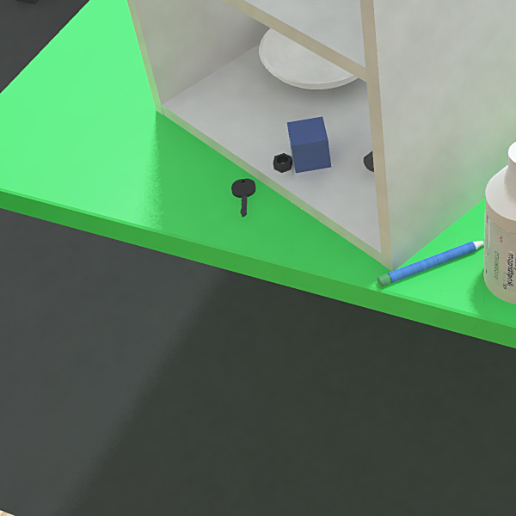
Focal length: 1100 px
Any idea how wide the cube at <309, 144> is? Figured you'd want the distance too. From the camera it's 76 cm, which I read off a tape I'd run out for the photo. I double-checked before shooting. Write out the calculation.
Depth = 76.0 cm (your figure)
Edge pixels: (290, 147), (328, 141)
Size in the image = √((328 - 290)² + (147 - 141)²) = 38 px
Physical size = depth · size in the image / focal length = 76.0 · 38 / 1100 = 2.6 cm
